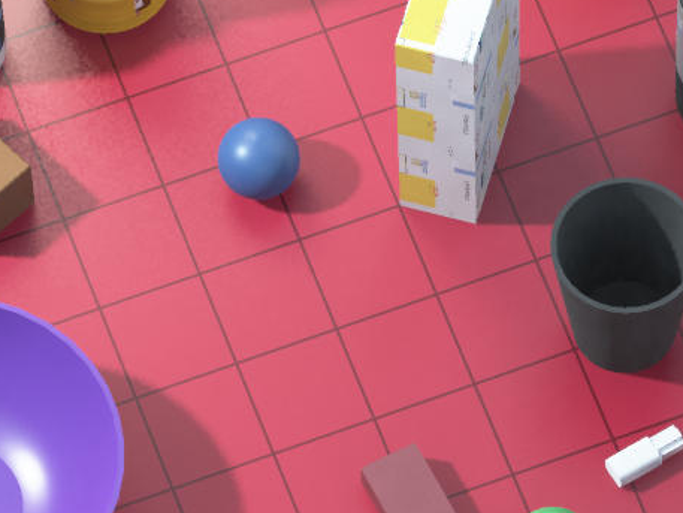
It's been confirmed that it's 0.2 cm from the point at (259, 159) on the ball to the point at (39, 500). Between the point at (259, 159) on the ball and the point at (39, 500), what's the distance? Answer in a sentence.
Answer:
That 0.2 cm doesn't fit this picture. I'd estimate 0.2 m.
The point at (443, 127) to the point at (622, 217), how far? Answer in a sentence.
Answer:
I get 0.1 m.
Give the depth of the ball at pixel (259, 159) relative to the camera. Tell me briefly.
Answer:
Around 4.5 m.
